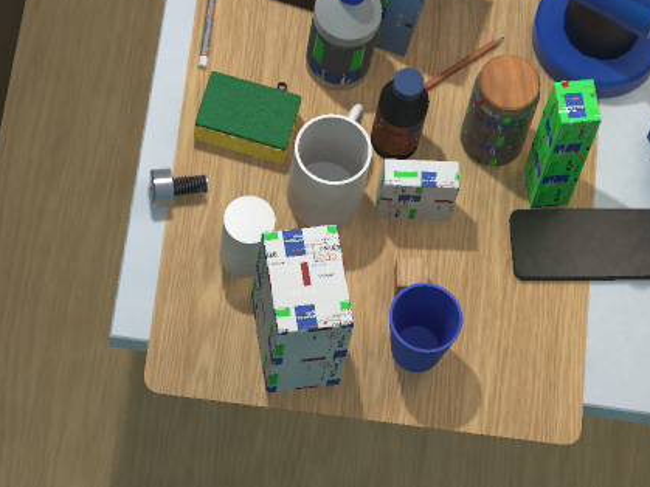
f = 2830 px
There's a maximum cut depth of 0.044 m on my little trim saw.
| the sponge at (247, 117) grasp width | 0.1 m |
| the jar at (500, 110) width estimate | 0.06 m |
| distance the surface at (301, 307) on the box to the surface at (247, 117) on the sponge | 0.28 m |
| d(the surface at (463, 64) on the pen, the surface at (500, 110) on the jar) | 0.16 m |
